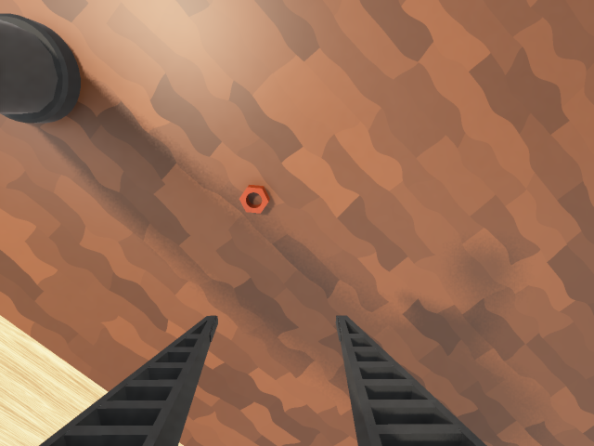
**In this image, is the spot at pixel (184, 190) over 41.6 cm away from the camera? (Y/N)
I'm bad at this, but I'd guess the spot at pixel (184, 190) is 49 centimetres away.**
N

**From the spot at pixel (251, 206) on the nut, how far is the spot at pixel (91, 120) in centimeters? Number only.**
17.8

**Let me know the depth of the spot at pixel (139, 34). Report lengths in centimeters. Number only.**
29.9

